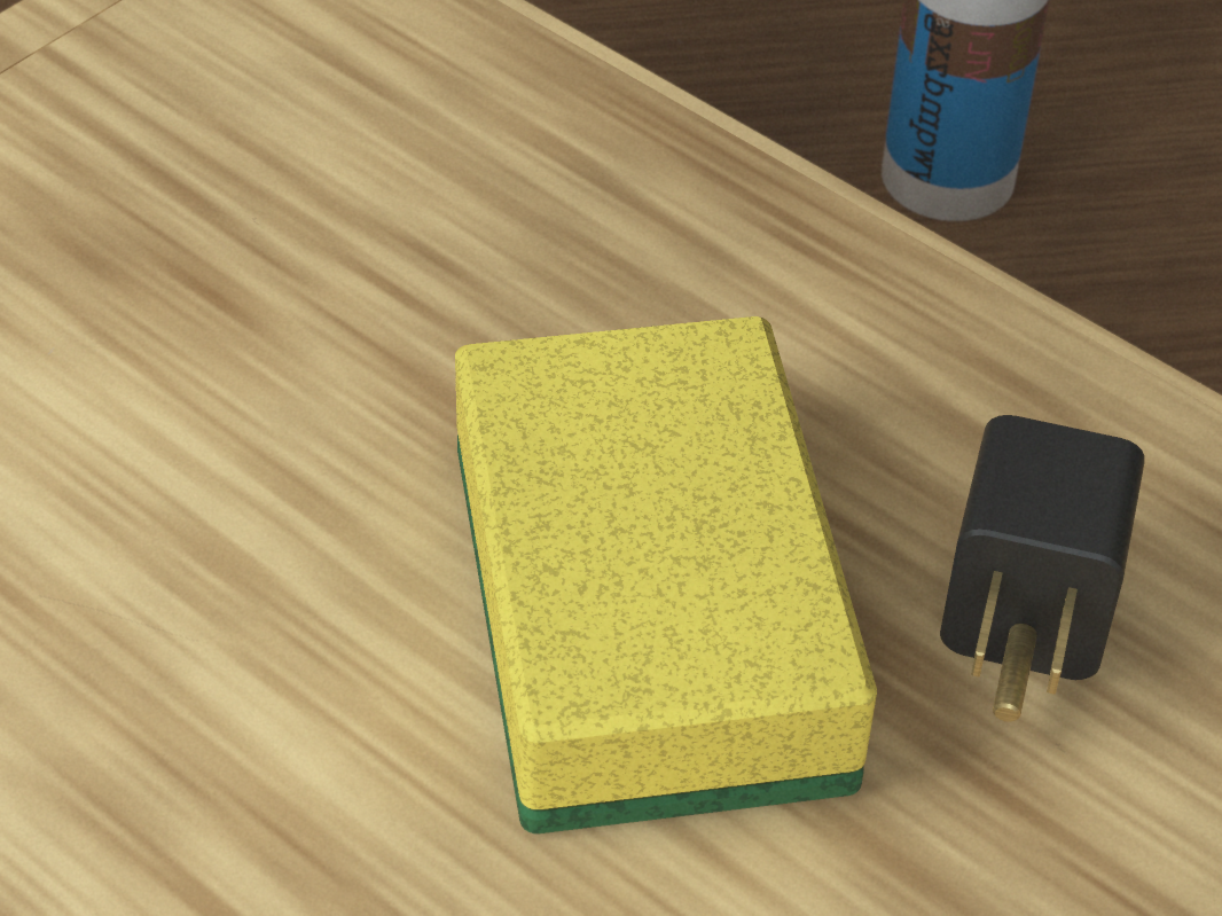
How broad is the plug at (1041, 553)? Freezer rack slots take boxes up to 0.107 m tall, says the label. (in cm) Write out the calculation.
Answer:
Distance: about 43.6 cm
Opposite edges: (955, 556), (1119, 591)
Apparent span = sqrt((1119 - 955)^2 + (591 - 556)^2) = 168 px
Focal length: about 2590 px
True span = distance * apparent span / focal length = 43.6 * 168 / 2590 = 2.8 cm
